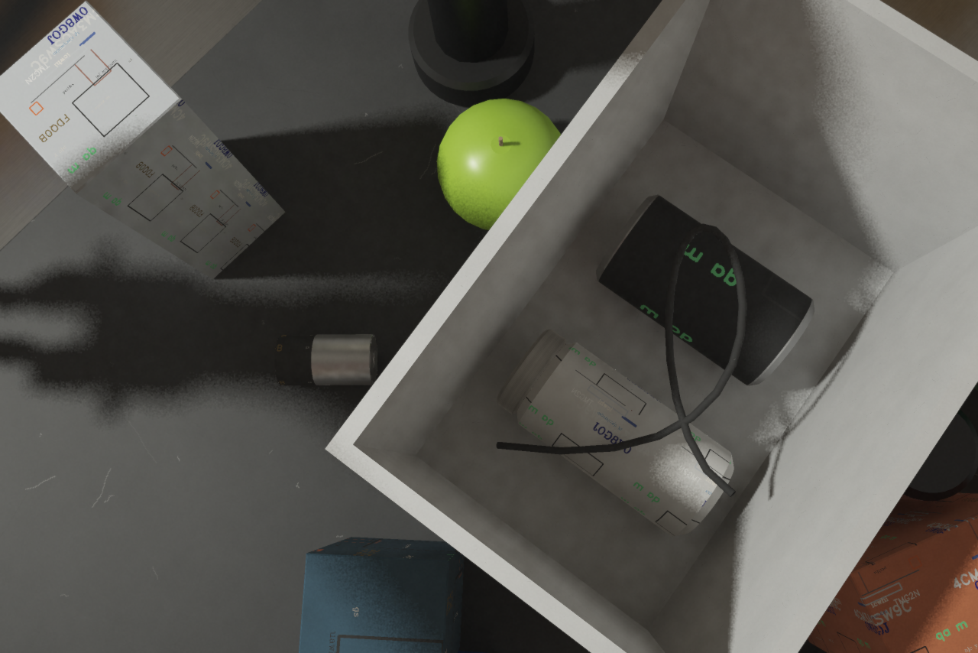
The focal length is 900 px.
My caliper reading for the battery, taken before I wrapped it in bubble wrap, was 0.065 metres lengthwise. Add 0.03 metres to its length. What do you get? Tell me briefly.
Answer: It works out to 0.095 metres.
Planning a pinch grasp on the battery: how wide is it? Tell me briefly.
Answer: The battery has a width of 0.032 metres.
